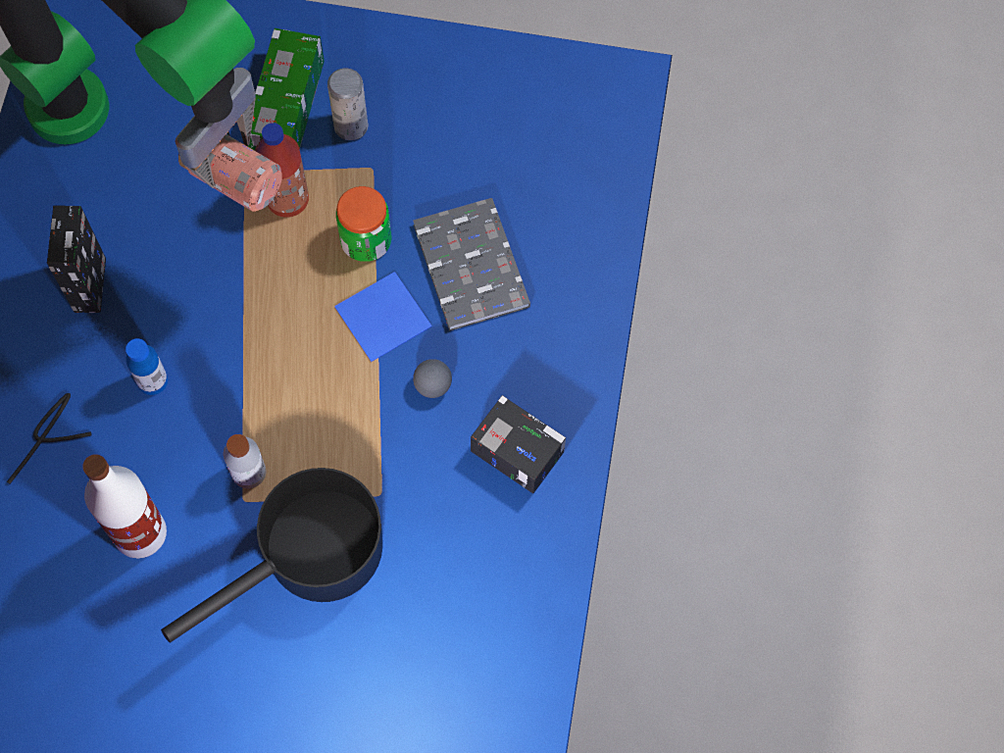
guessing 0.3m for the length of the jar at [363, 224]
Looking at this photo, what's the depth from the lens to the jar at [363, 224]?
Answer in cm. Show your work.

Actual size ≈ 11.7 cm
Edges: (357, 186), (369, 260)
Size in pixels = √((369 − 357)² + (260 − 186)²) = 75 px
Focal length ≈ 1690 px
Depth = focal length × actual size / size in pixels = 1690 × 11.7 / 75 = 263.6 cm
